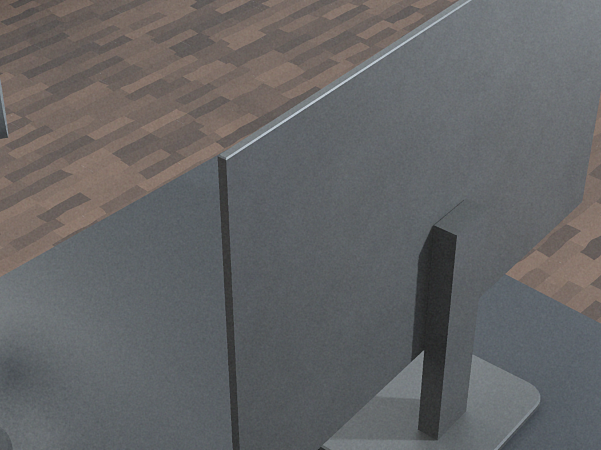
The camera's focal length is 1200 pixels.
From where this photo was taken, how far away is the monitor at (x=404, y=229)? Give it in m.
The depth is 1.076 m.
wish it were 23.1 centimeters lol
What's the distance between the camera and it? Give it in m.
I'd say 1.076 m.
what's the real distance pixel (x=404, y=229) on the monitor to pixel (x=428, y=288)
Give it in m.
About 0.11 m apart.
